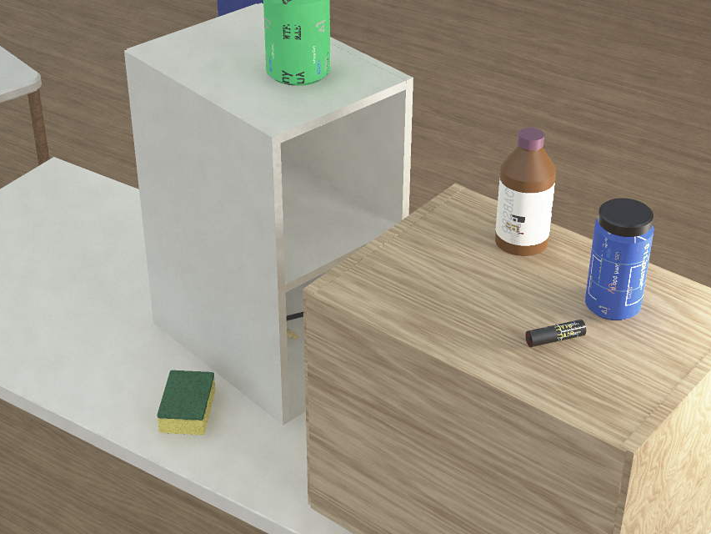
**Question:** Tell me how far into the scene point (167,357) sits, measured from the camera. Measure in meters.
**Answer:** The z-distance from the camera to point (167,357) is 1.95 m.

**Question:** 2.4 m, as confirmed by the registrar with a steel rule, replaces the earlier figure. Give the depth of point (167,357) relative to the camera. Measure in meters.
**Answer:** The camera is separated from point (167,357) by 2.4 m.

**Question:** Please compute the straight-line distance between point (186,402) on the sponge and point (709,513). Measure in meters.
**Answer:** The straight-line distance between point (186,402) on the sponge and point (709,513) is 0.88 m.

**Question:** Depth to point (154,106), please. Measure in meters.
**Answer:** The depth of point (154,106) is 2.15 m.

